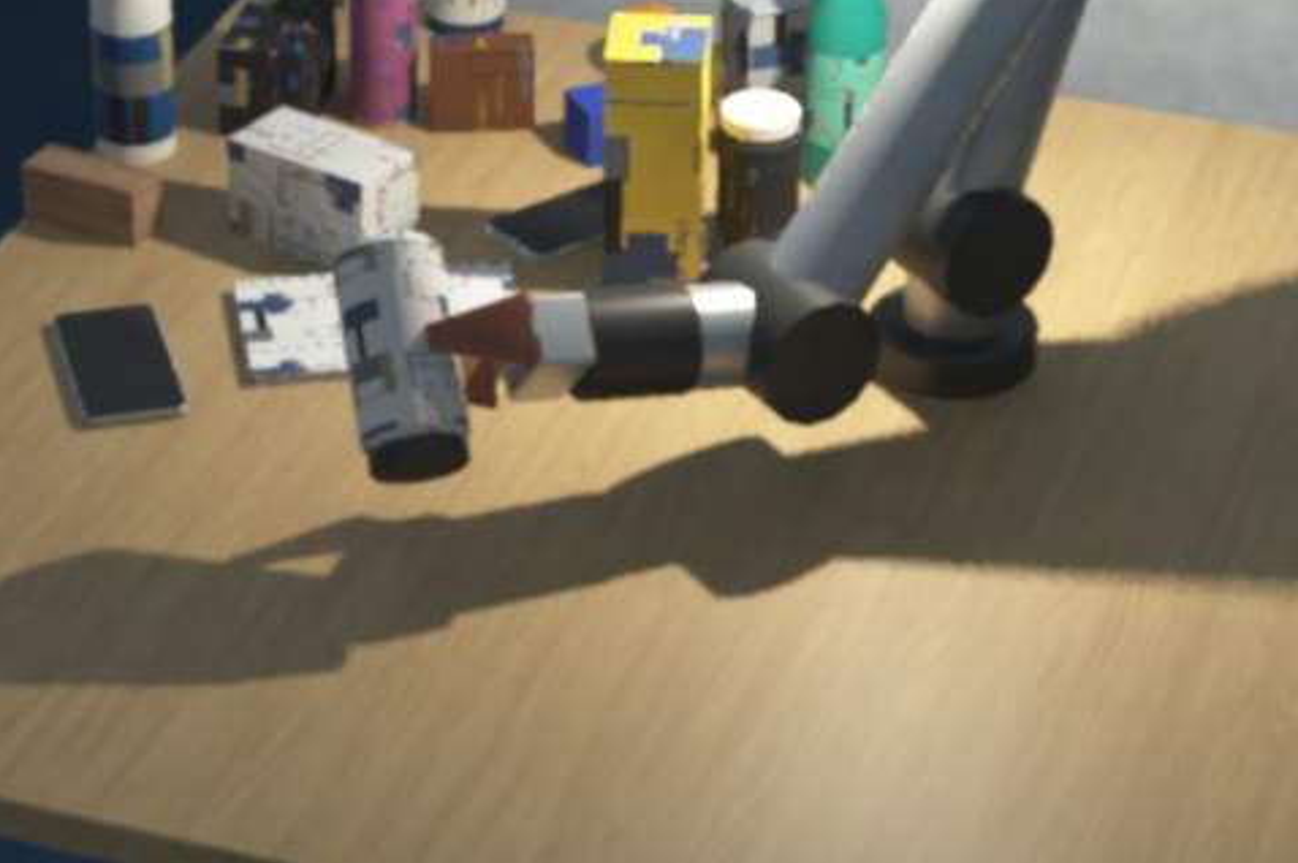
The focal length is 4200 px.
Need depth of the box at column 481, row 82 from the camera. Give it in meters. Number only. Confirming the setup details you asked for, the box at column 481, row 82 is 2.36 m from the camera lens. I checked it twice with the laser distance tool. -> 2.36
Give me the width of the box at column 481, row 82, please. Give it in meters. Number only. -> 0.06
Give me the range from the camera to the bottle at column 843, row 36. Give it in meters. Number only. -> 2.26
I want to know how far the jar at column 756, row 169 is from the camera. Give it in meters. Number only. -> 2.2
